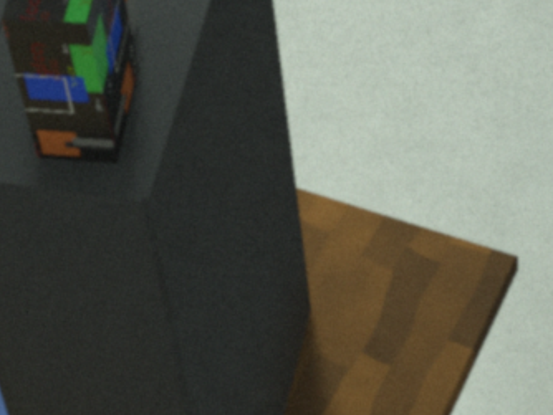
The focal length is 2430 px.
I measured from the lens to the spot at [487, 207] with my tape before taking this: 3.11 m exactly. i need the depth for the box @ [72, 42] The depth is 1.52 m.
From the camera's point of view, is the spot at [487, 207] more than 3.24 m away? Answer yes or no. No
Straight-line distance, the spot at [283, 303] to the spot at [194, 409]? Straight line: 0.31 m.
